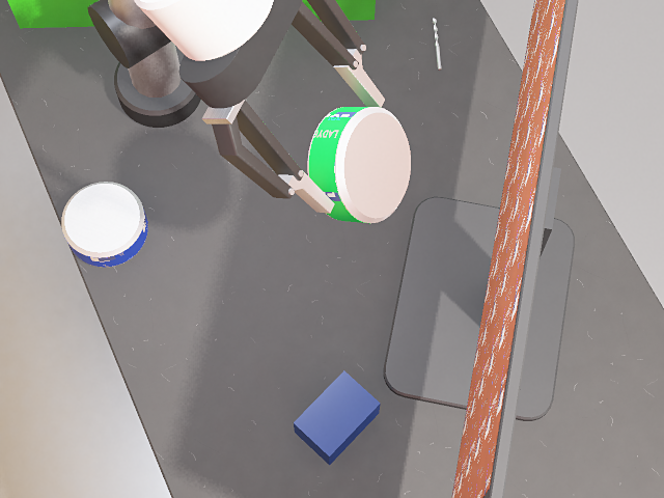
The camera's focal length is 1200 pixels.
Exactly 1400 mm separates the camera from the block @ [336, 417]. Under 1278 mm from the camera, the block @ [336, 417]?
no
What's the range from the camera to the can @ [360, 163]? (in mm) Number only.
1050
